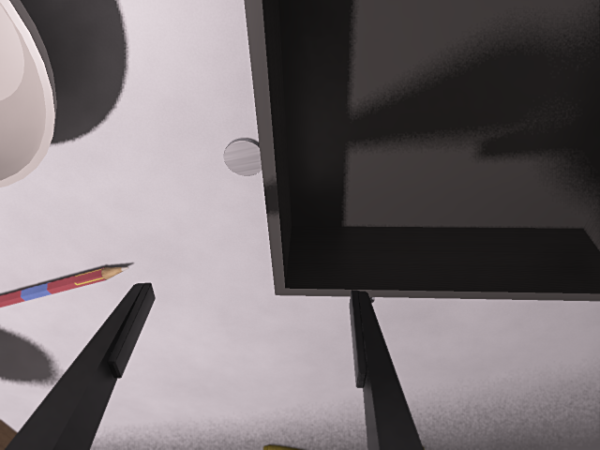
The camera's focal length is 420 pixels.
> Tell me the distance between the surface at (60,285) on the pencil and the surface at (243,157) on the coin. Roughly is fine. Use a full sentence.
From the surface at (60,285) on the pencil to the surface at (243,157) on the coin it is 15 cm.
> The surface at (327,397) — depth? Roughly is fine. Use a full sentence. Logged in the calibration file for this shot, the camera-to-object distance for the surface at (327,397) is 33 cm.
The camera sees the surface at (327,397) at a depth of 33 cm.
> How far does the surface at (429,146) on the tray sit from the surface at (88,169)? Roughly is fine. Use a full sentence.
In the real scene, the surface at (429,146) on the tray and the surface at (88,169) are separated by 16 cm, point to point.
